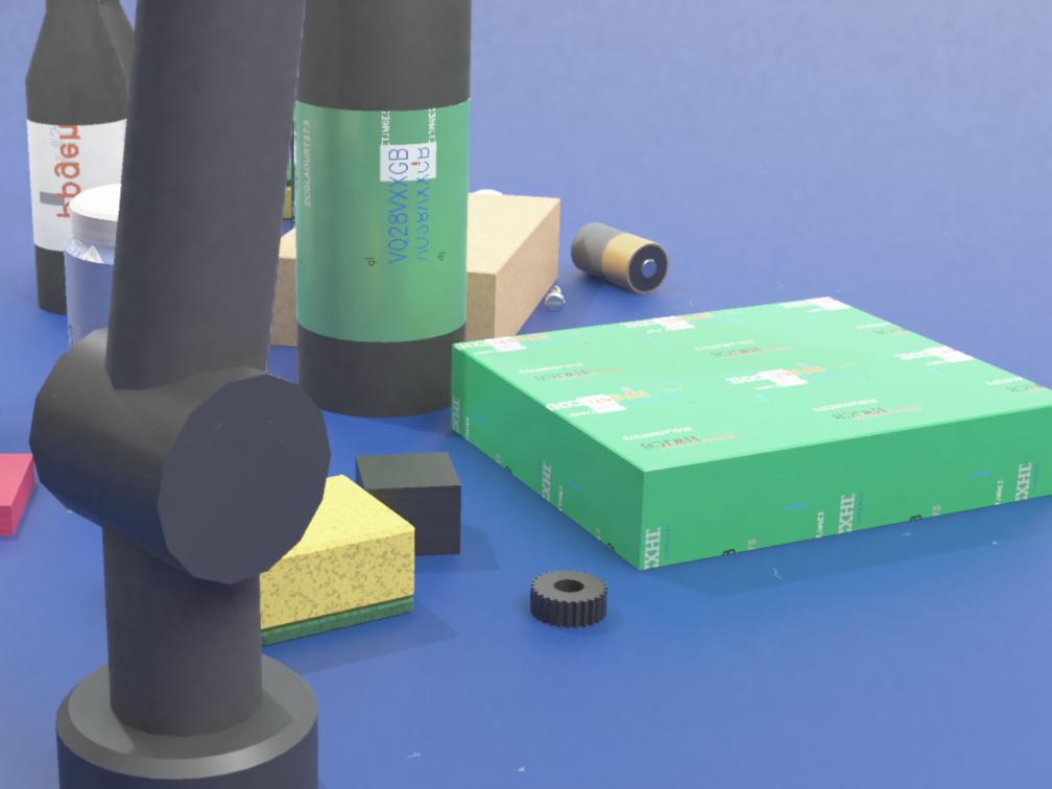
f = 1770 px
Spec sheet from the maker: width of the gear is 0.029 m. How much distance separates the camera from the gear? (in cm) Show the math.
Actual span = 2.9 cm (from the question)
Edges: (530, 599), (606, 599)
Span in the image = 606 - 530 = 76 px
Depth = focal length · actual span / span in the image = 1770 · 2.9 / 76 = 67.5 cm
